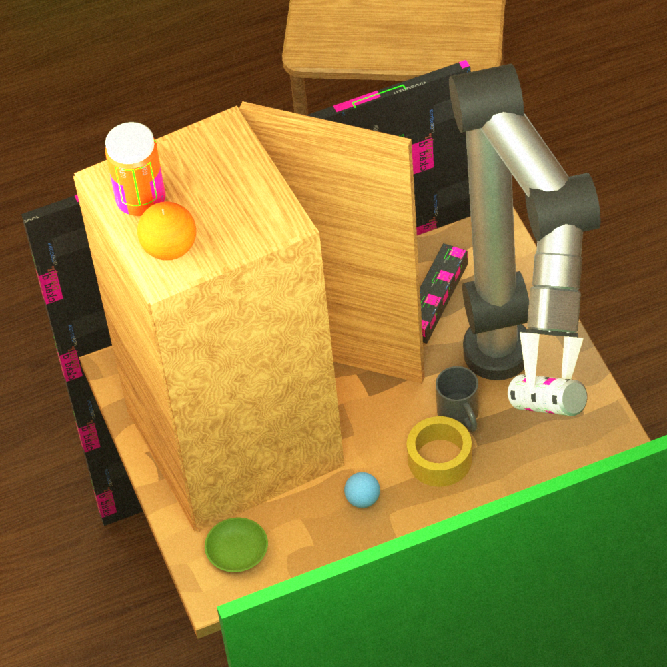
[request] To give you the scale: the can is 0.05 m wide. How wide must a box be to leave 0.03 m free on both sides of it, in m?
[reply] That would be 0.11 m.
